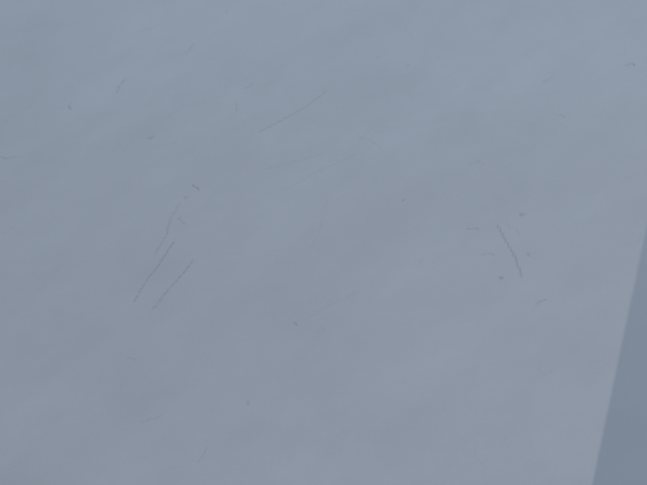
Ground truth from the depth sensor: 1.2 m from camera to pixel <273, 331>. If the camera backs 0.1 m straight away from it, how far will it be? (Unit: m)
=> It works out to 1.3 m.
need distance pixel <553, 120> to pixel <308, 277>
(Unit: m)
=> Straight line: 0.112 m.
